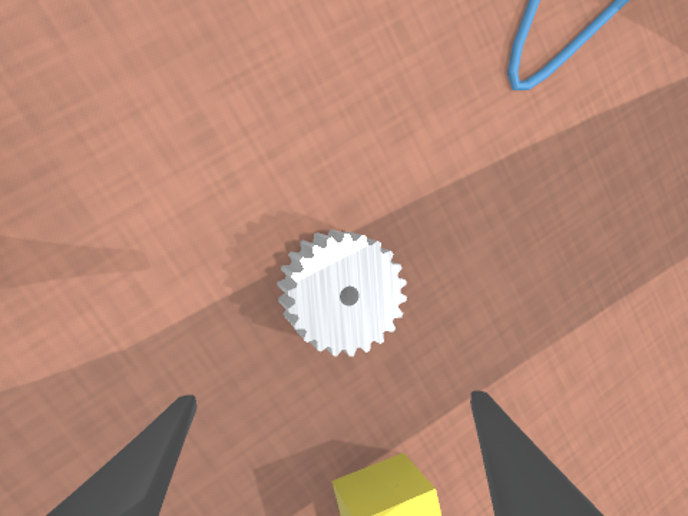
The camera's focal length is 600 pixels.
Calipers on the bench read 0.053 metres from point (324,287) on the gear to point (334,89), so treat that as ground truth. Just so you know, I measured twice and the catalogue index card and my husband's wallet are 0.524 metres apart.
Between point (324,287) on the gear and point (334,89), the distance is 0.053 metres.
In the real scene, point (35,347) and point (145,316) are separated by 0.025 metres, point to point.
